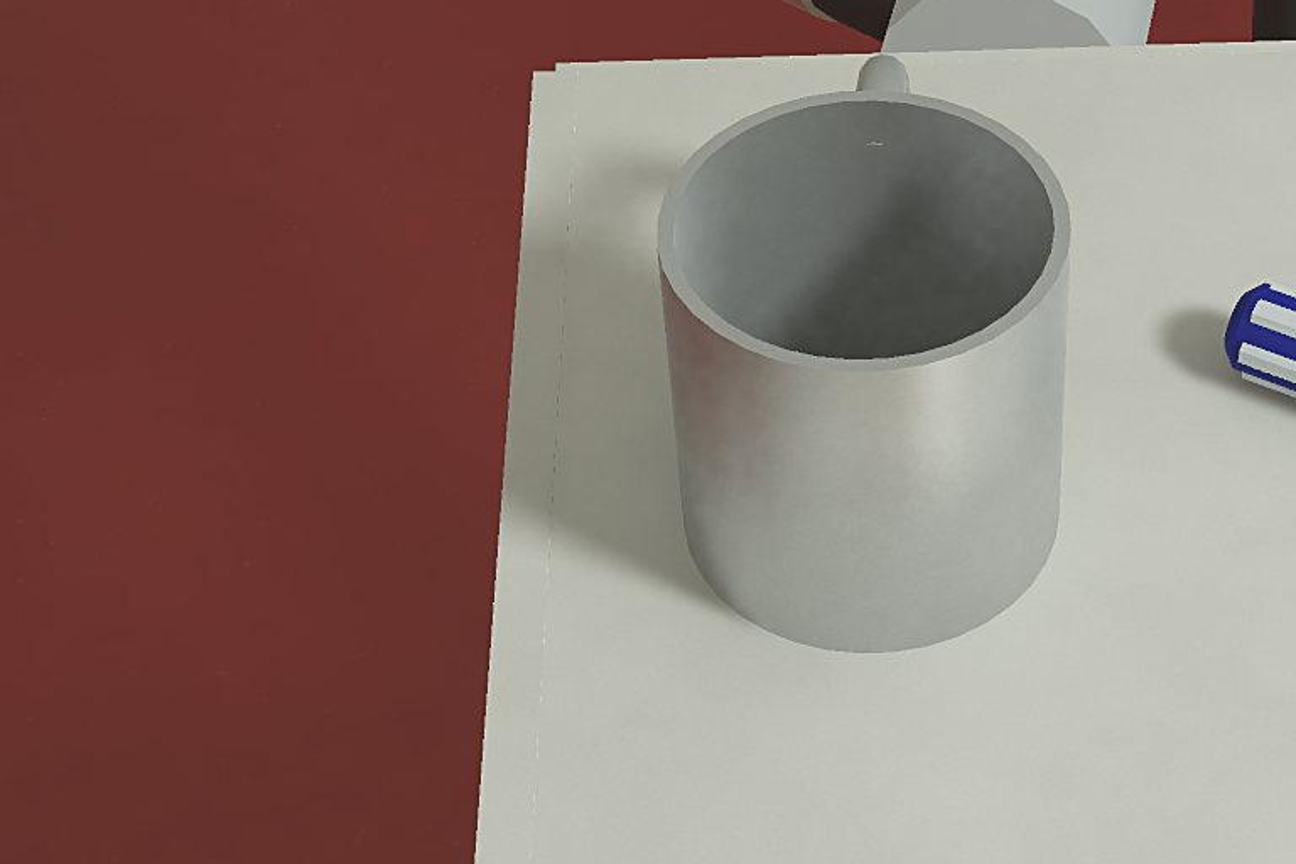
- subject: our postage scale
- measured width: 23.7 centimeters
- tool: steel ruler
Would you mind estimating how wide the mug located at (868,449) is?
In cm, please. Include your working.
Depth ≈ 56.0 cm
Opposite edges: (670, 374), (1065, 336)
Apparent size = √((1065 − 670)² + (374 − 336)²) = 397 px
Focal length ≈ 3060 px
Physical size = depth × apparent size / focal length = 56.0 × 397 / 3060 = 7.3 cm
